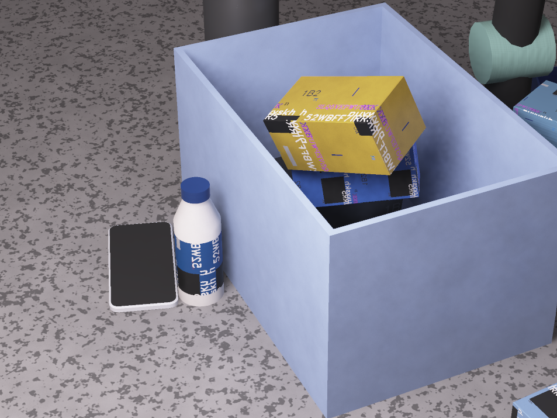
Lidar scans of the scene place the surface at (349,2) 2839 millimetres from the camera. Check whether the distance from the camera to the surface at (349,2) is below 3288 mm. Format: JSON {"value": true}
